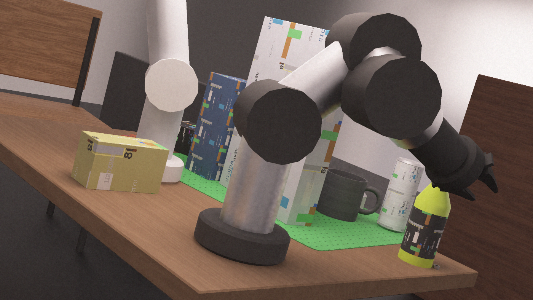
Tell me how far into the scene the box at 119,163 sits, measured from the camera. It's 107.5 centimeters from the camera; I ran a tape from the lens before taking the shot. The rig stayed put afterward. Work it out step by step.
Depth = 107.5 cm, as given
No estimate is needed, so the answer is 107.5 cm.
